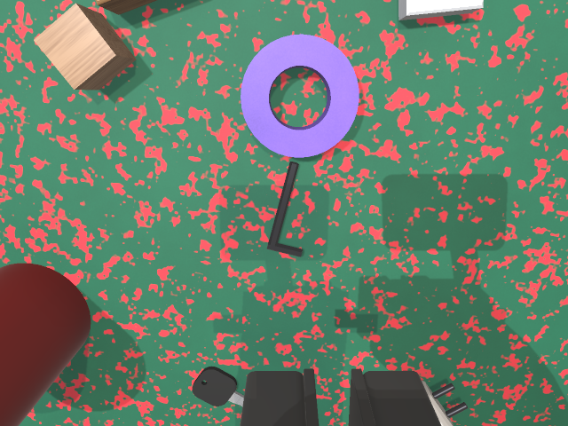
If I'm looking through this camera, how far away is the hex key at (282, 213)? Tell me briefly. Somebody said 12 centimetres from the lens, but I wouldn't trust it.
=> Roughly 23.9 centimetres from the viewpoint.
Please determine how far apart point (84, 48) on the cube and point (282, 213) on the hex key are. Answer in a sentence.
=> My estimate is 13.2 centimetres.
